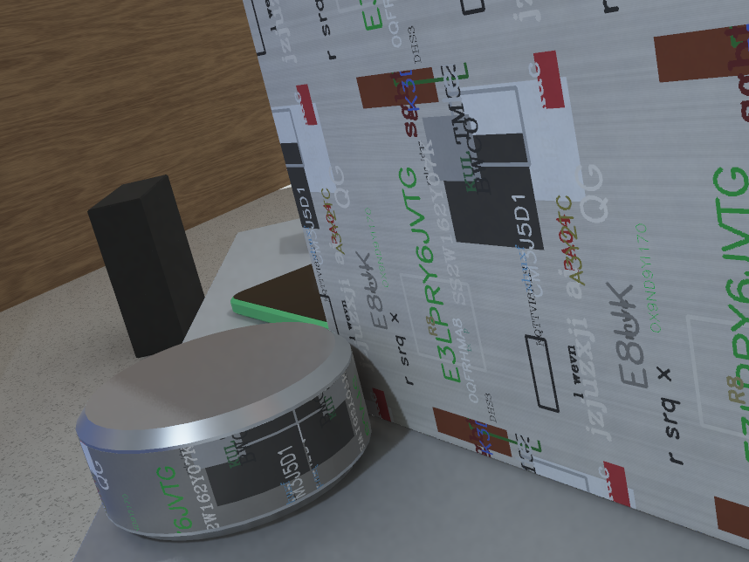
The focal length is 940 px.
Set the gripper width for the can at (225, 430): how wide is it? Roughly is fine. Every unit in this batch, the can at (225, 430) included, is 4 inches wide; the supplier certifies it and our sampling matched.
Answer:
4 inches
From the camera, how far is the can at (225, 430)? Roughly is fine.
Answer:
12 inches
